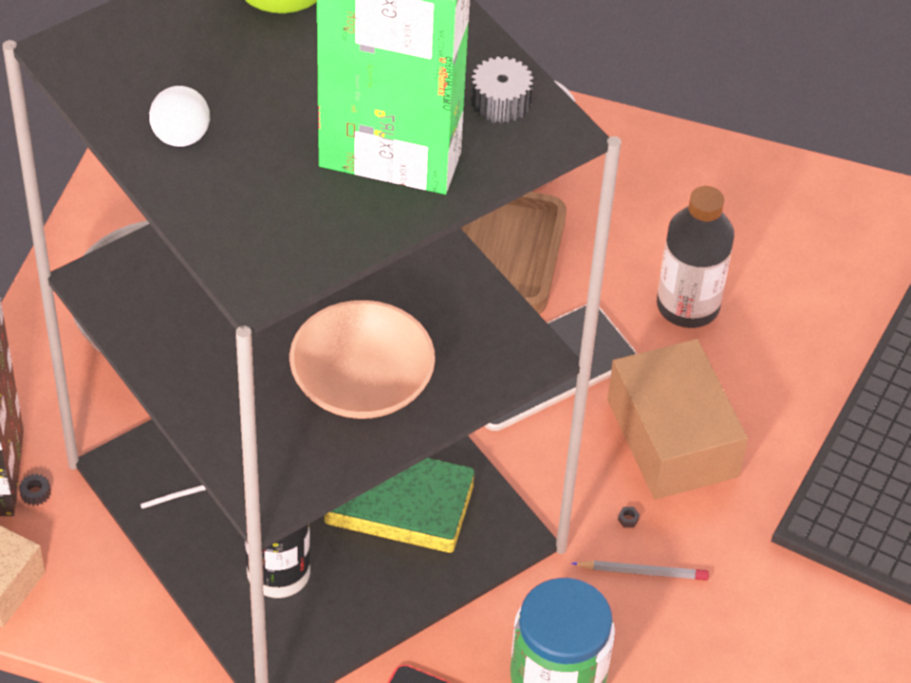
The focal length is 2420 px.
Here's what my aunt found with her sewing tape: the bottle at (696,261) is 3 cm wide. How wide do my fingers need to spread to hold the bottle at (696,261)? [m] 0.03
